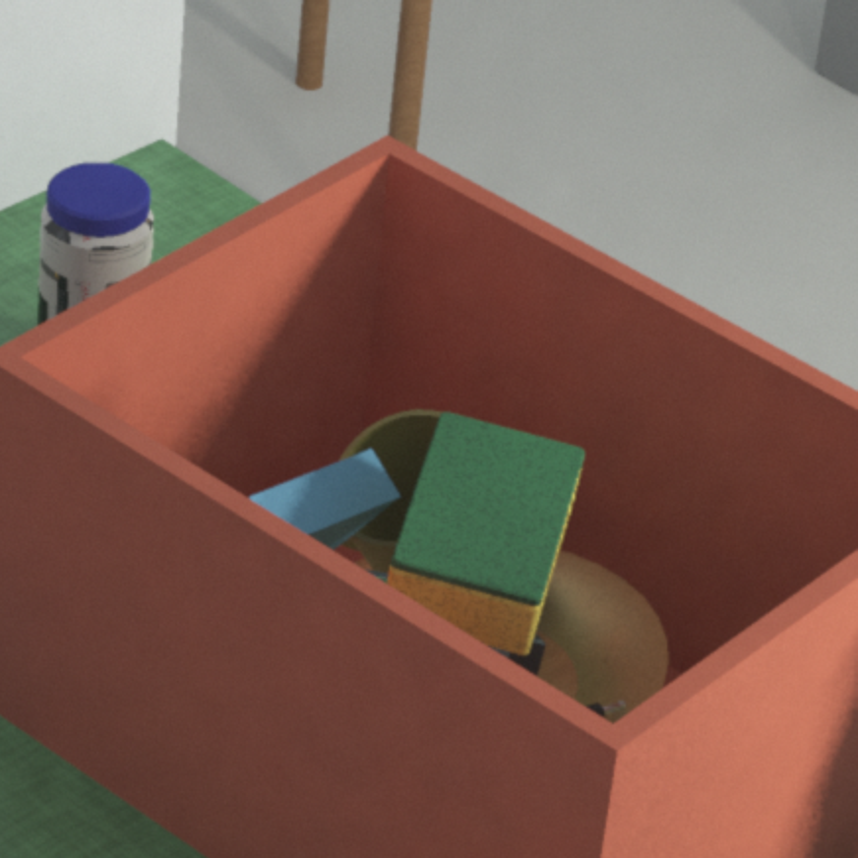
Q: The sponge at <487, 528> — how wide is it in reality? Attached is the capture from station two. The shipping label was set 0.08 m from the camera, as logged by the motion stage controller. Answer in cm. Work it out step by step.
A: Depth ≈ 197.1 cm
Edge pixels: (408, 510), (555, 552)
Size in the image = √((555 − 408)² + (552 − 510)²) = 153 px
Focal length ≈ 4120 px
Actual size = depth × size in the image / focal length = 197.1 × 153 / 4120 = 7.3 cm
